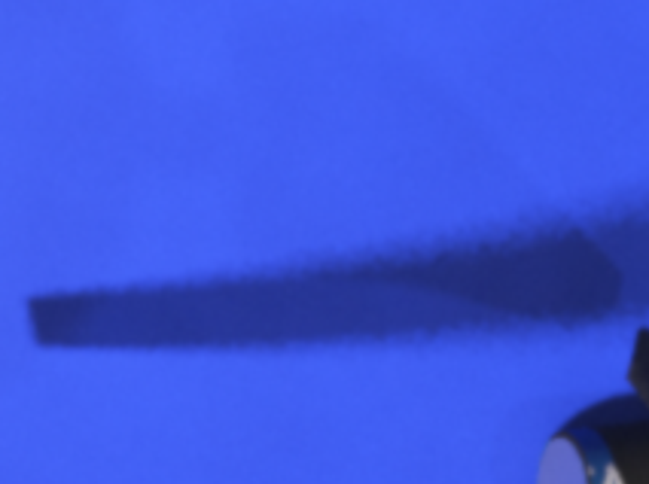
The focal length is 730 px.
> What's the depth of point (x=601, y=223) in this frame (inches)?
4
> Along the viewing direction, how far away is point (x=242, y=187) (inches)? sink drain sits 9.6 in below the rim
3.7
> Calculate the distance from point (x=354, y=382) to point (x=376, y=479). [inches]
0.8
